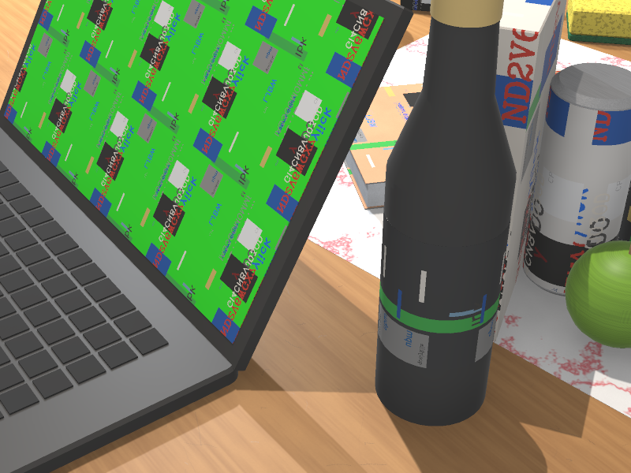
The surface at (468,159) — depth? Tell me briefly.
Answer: 42.6 cm.
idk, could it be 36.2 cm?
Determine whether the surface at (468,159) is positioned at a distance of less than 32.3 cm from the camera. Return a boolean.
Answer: False
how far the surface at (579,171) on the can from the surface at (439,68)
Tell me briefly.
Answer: About 16.4 cm apart.
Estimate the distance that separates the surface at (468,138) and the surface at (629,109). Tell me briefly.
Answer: 14.4 cm
